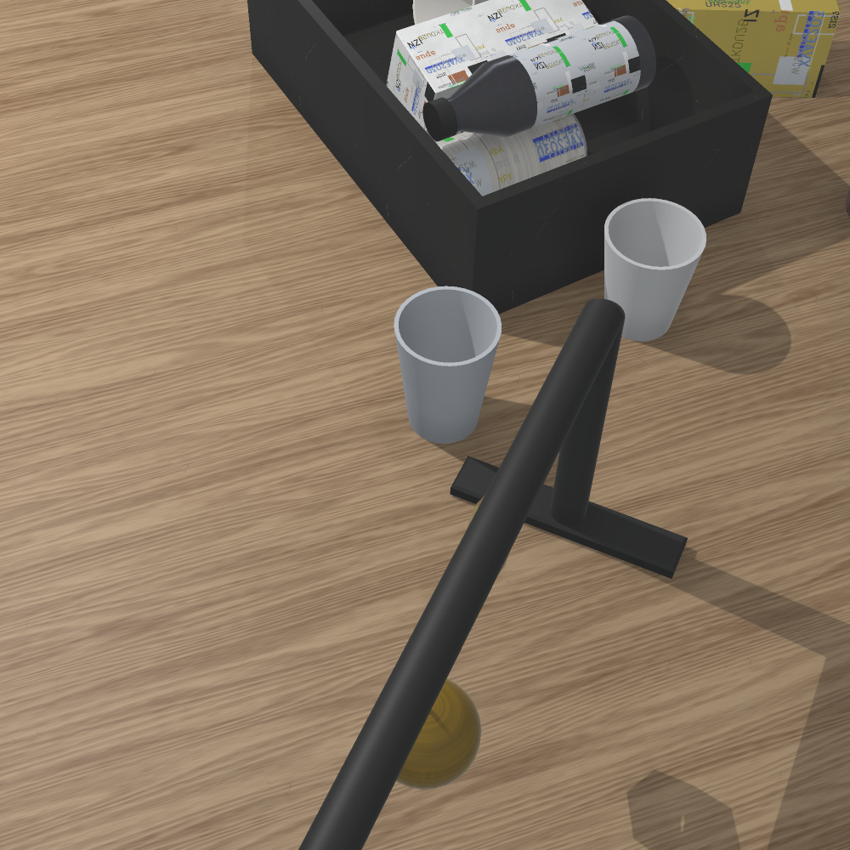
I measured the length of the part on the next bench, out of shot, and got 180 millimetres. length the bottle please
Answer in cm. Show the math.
Depth ≈ 106.1 cm
Edges: (425, 124), (652, 44)
Apparent size = √((652 − 425)² + (124 − 44)²) = 241 px
Focal length ≈ 1380 px
Real size = depth × apparent size ÷ focal length = 106.1 × 241 ÷ 1380 = 18.5 cm
